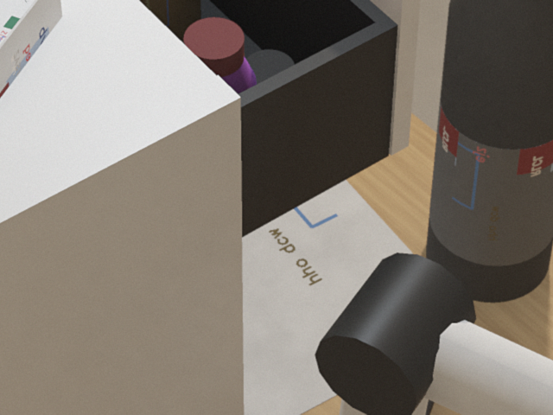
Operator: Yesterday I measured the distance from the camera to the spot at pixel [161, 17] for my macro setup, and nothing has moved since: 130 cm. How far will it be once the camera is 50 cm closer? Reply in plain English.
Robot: It works out to 80 cm.
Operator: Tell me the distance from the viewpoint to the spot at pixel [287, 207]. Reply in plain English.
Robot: The camera is 125.4 cm from the spot at pixel [287, 207].
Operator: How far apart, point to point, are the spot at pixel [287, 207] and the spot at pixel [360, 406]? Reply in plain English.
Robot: Straight line: 18.3 cm.
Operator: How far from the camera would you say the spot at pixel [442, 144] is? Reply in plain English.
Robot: 157 cm from the camera.
